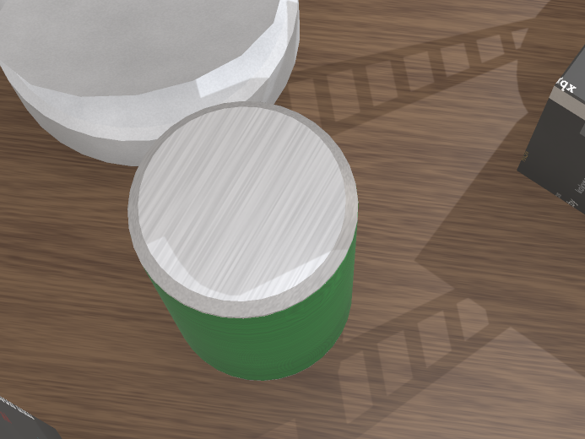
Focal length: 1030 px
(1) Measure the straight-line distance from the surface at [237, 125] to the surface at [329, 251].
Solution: 5.2 cm
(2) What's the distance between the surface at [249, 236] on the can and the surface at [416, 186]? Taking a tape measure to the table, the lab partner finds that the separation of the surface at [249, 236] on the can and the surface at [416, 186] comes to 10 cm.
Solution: 10 cm
